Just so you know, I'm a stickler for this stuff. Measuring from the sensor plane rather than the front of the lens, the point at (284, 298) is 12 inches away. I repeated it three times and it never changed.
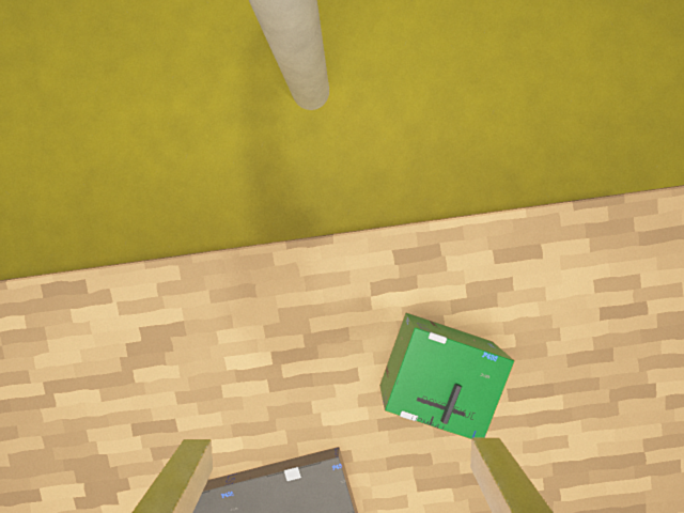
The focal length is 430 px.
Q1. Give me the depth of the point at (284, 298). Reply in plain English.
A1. It's 12 inches away.

